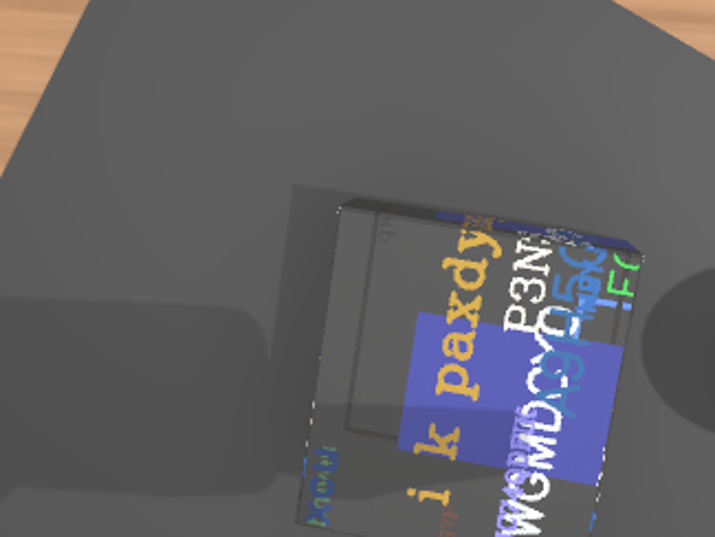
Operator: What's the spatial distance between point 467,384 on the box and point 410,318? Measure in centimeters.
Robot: It comes to 1.9 cm.
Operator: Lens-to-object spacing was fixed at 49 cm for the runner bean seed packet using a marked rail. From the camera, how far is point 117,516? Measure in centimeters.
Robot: It's roughly 22.4 cm from the lens.
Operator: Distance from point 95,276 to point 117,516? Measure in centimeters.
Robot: Approximately 6.6 cm.
